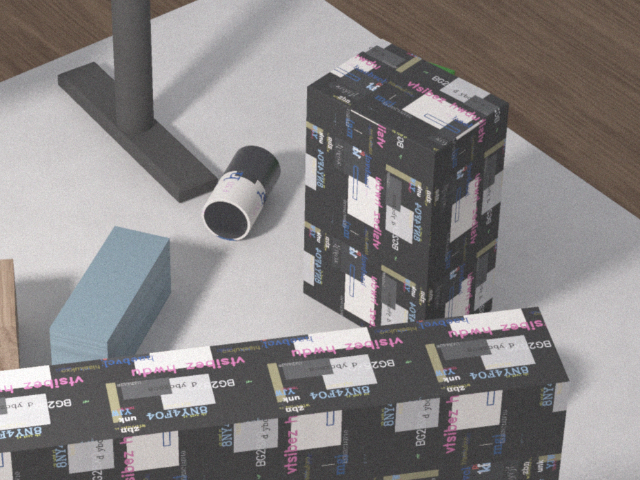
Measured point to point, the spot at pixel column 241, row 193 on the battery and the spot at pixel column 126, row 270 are 0.11 metres apart.
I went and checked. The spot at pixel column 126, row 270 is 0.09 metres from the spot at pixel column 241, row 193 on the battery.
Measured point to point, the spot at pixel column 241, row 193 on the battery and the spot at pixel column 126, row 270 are 0.09 metres apart.
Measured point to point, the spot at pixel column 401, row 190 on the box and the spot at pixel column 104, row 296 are 0.15 metres apart.
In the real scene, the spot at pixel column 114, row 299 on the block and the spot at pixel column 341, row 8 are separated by 1.59 metres, point to point.
